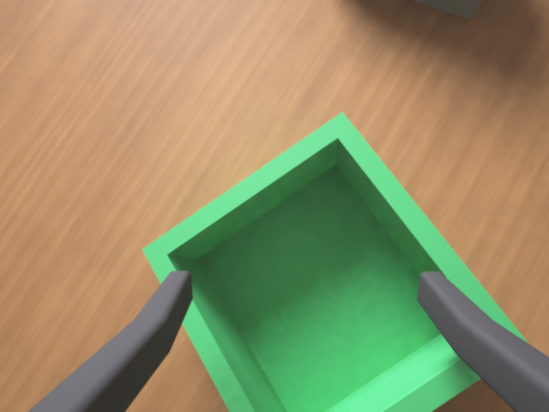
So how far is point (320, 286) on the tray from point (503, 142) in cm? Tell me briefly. The distance is about 11 cm.
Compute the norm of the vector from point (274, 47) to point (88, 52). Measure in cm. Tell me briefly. Approximately 11.5 cm.
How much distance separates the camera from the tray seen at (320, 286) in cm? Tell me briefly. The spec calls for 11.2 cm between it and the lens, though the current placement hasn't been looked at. It's 16 cm away.
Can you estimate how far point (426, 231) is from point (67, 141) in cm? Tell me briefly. They're about 19.6 cm apart.
